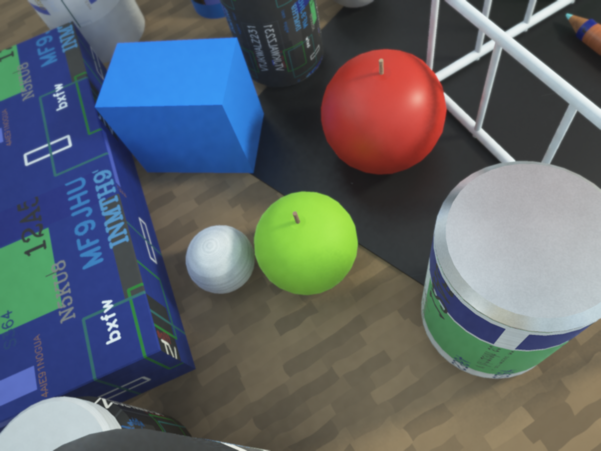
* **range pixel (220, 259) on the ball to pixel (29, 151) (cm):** 15.9
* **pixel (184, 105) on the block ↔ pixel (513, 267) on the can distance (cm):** 20.6
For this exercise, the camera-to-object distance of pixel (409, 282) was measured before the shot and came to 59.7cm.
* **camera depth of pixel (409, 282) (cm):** 59.7
